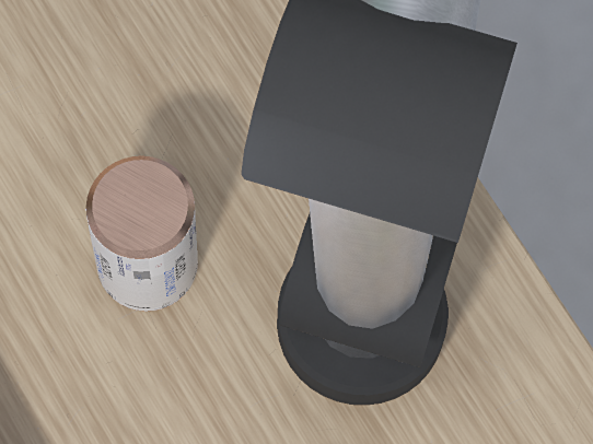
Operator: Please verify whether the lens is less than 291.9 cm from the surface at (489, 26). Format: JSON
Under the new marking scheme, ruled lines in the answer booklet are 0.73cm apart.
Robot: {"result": true}
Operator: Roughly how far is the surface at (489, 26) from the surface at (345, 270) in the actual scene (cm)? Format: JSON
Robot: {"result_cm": 118.6}
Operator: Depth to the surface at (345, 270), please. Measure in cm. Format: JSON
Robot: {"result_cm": 115.5}
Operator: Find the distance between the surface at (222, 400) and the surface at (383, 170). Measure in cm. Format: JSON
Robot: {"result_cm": 61.1}
